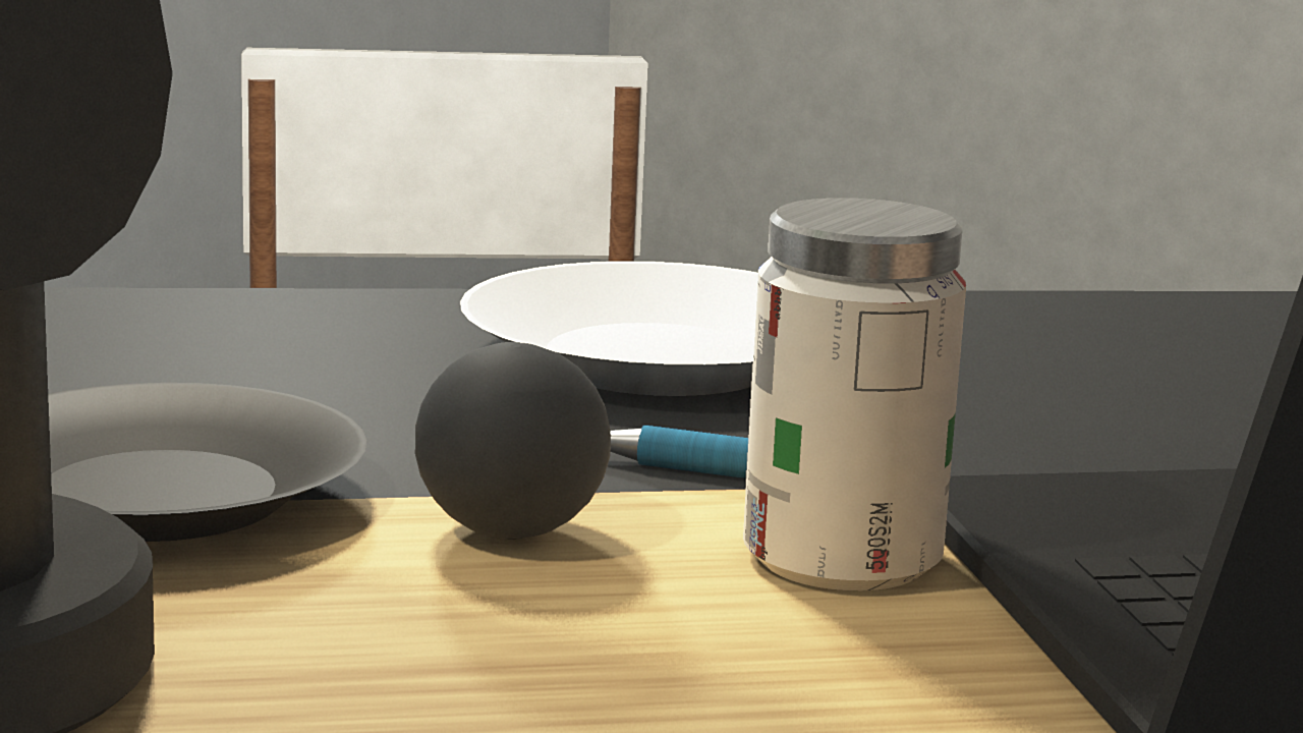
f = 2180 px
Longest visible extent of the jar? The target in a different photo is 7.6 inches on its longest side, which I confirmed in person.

5.1 inches

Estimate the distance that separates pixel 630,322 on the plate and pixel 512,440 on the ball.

12.1 inches

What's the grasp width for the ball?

2.5 inches

